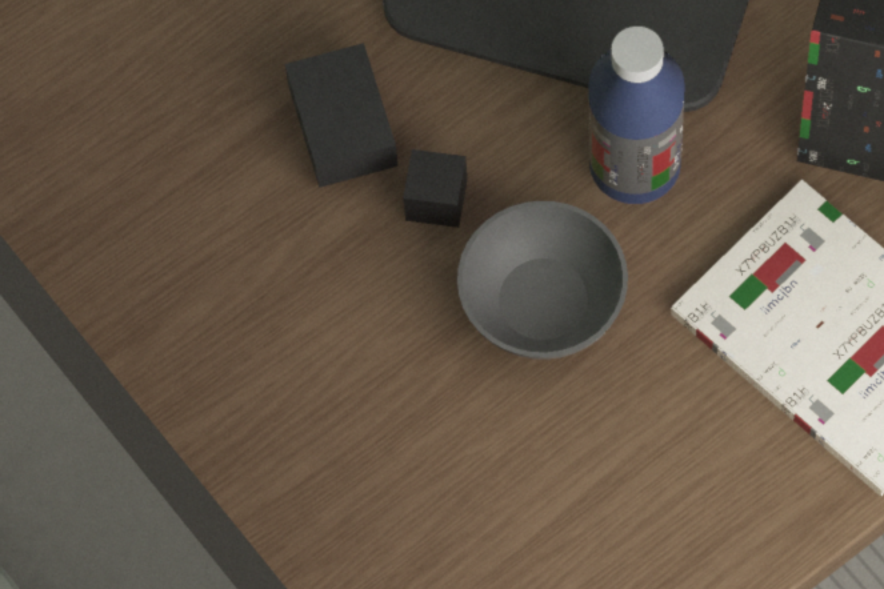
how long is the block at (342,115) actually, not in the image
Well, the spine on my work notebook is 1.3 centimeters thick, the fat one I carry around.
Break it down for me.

Distance from the camera ≈ 237.1 cm
Edges: (323, 54), (360, 175)
Size in the image = √((360 − 323)² + (175 − 54)²) = 127 px
Focal length ≈ 3860 px
Real size = distance from the camera × size in the image / focal length = 237.1 × 127 / 3860 = 7.8 cm
